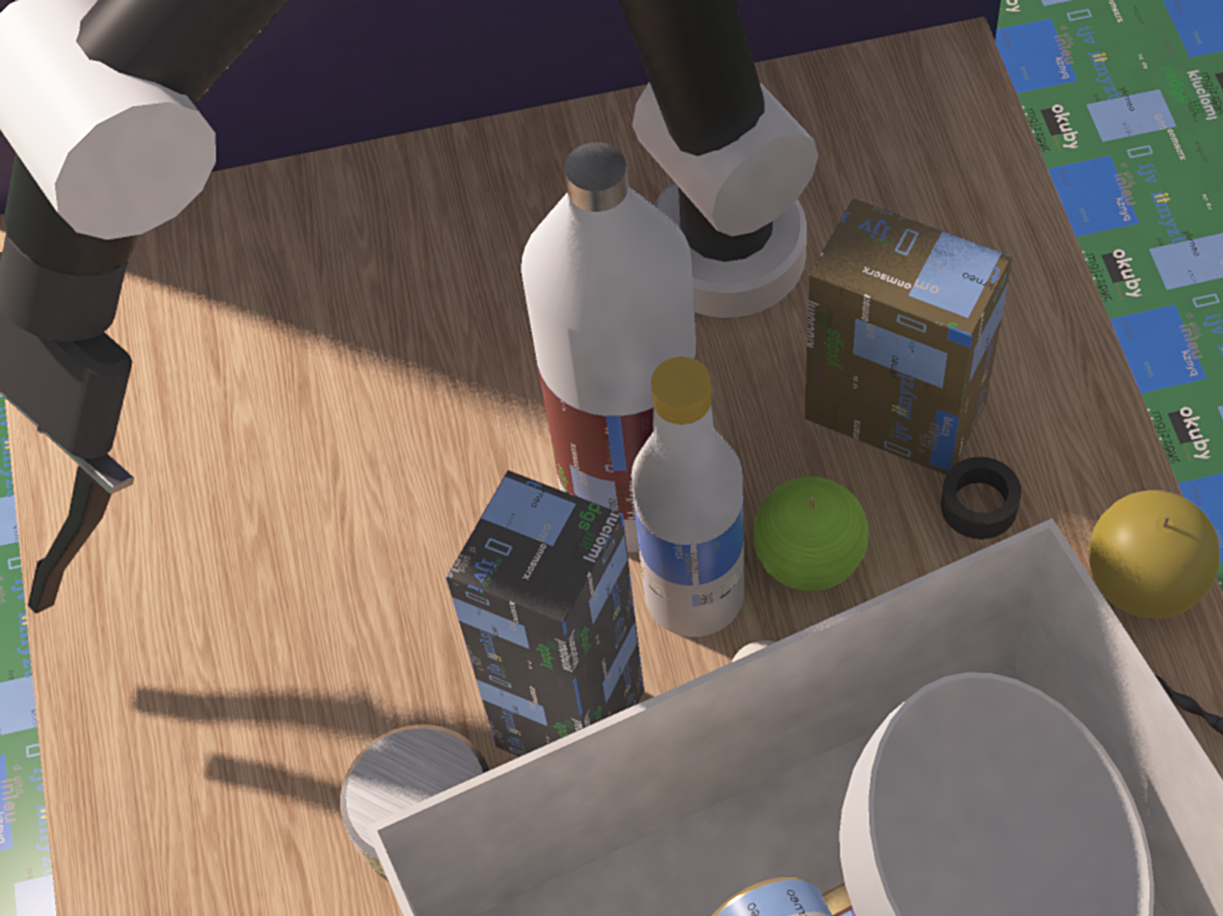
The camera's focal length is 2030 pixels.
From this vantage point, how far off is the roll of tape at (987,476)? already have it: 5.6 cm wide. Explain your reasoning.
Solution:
Real span ≈ 5.6 cm, as given
Edge pixels: (943, 490), (1019, 505)
Apparent span = sqrt((1019 - 943)^2 + (505 - 490)^2) = 77 px
Depth = focal length * real span / apparent span = 2030 * 5.6 / 77 = 147.6 cm
